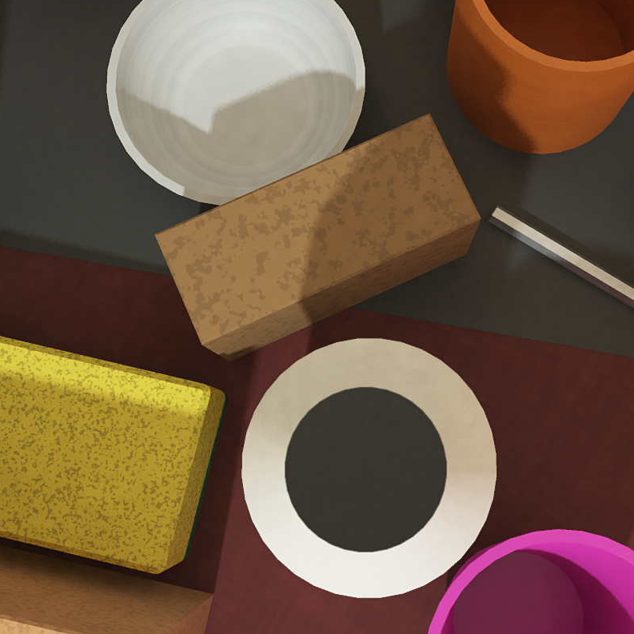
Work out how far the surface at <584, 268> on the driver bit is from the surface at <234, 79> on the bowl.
141 mm
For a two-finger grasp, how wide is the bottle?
58 mm
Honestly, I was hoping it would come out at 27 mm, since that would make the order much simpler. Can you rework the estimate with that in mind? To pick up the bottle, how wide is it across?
58 mm
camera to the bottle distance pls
189 mm
